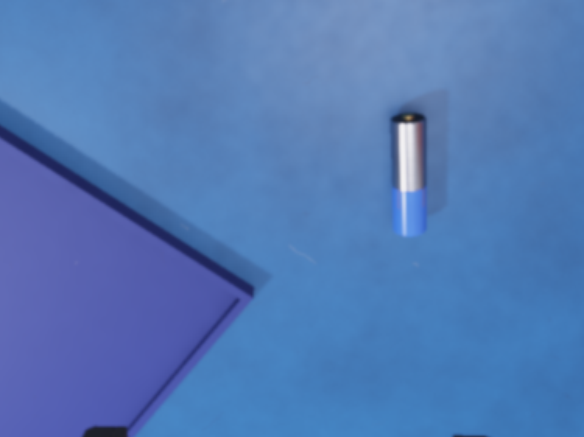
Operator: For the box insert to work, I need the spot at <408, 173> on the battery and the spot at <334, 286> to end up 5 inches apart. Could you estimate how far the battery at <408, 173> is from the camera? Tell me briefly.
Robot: The battery at <408, 173> is at a depth of 12 inches.
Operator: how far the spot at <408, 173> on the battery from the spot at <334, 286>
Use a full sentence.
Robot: The vector from the spot at <408, 173> on the battery to the spot at <334, 286> has a length of 3 inches.
